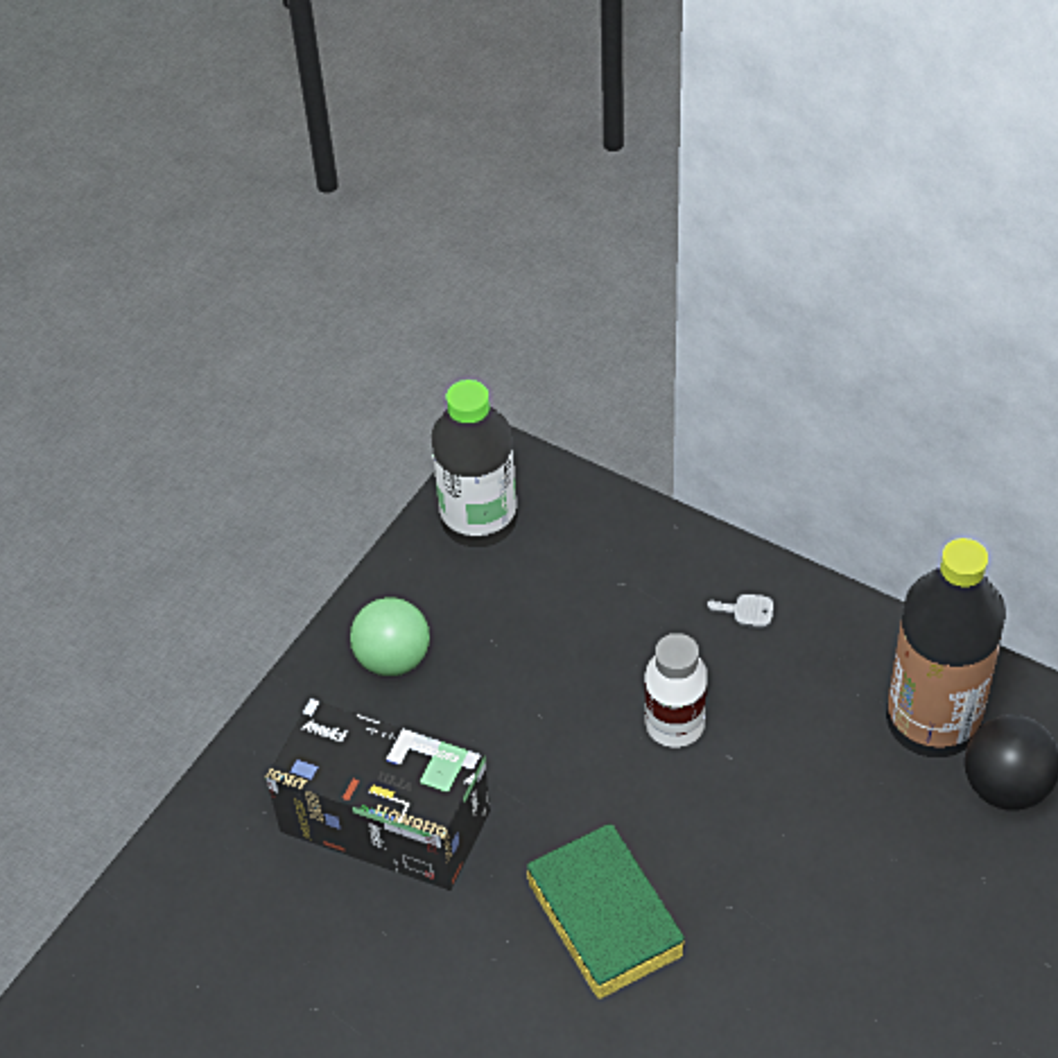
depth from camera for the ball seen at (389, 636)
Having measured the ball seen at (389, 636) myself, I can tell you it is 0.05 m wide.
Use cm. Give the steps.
True span ≈ 5.0 cm (from the question)
Opposite edges: (351, 637), (428, 637)
Span in the image = 428 - 351 = 77 px
Focal length ≈ 2160 px
Depth = focal length · true span / span in the image = 2160 · 5.0 / 77 = 140.3 cm
